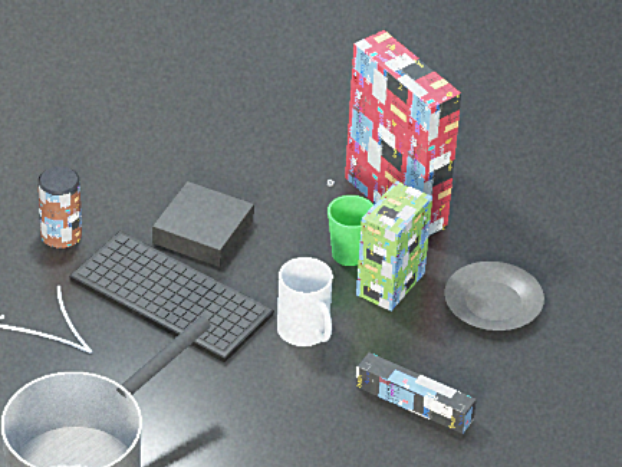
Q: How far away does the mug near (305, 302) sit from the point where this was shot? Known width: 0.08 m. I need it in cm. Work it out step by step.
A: Real size ≈ 8.0 cm (from the question)
Edges: (279, 301), (329, 301)
Size in pixels = 329 − 279 = 50 px
Focal length ≈ 2460 px
Depth = focal length × real size / size in pixels = 2460 × 8.0 / 50 = 393.6 cm
